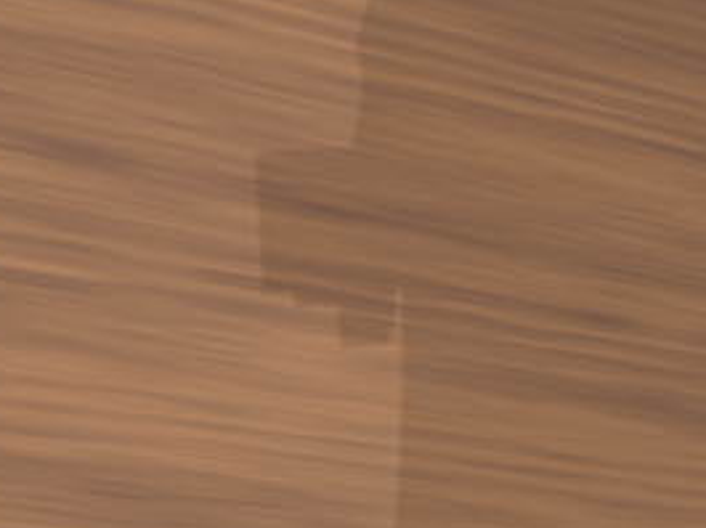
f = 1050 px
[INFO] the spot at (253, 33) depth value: 20.6 cm.
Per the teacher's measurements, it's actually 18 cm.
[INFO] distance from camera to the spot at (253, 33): 18 cm.
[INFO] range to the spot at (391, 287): 19.4 cm.
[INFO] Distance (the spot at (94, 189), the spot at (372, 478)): 7.5 cm.
